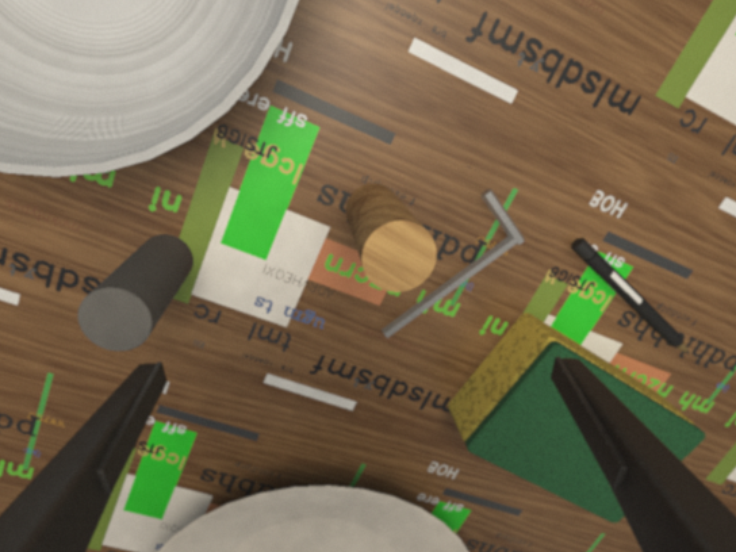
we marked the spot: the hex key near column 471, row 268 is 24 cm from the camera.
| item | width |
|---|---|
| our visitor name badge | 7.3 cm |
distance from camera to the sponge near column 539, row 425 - 24.1 cm
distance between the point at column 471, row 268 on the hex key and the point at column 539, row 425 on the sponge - 8.6 cm
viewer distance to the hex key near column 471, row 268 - 24 cm
